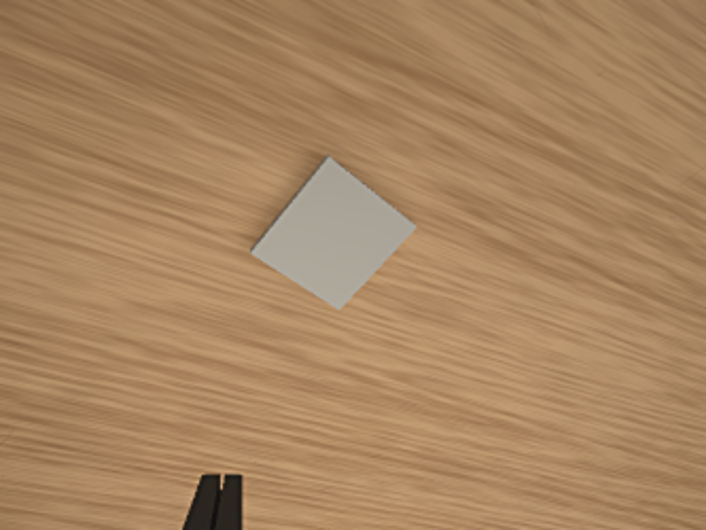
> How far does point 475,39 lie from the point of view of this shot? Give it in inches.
12.4 in
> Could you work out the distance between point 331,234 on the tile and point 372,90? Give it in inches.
3.4 in
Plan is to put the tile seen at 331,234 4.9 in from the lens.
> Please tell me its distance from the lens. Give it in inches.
13.5 in
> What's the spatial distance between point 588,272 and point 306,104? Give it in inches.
9.5 in
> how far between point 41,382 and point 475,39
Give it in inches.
13.7 in
